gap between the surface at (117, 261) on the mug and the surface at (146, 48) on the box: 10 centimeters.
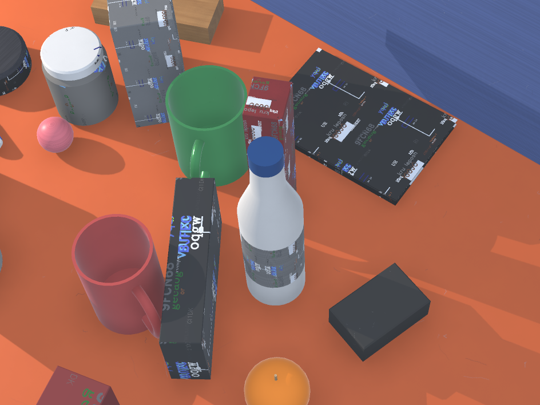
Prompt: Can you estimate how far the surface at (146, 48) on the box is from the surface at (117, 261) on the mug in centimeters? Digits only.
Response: 10

